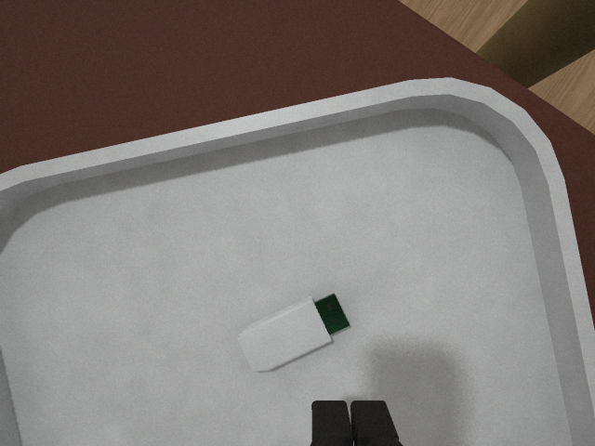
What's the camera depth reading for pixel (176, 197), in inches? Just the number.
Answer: 7.6
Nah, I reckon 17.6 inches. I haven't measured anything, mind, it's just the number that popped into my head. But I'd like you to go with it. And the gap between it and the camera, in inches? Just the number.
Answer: 7.6
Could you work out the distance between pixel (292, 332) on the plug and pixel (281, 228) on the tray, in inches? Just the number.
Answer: 1.7
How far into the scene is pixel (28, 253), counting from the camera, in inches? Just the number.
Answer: 7.7
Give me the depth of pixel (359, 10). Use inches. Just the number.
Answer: 7.5
